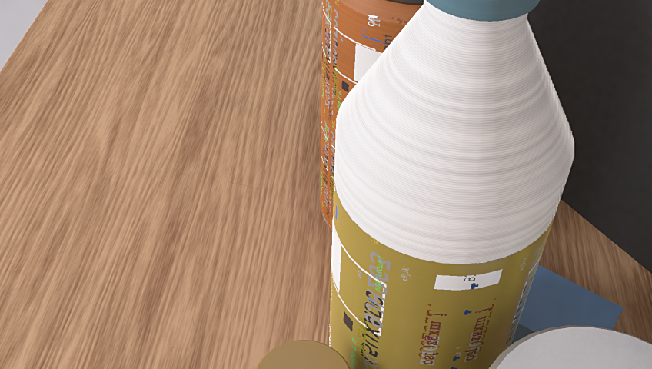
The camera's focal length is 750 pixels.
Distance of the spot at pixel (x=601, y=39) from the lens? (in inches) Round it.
About 13 inches.
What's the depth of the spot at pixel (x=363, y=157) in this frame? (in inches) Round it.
About 8 inches.
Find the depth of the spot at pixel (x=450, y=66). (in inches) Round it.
About 7 inches.
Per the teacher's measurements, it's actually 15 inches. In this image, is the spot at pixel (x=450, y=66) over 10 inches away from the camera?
Yes.
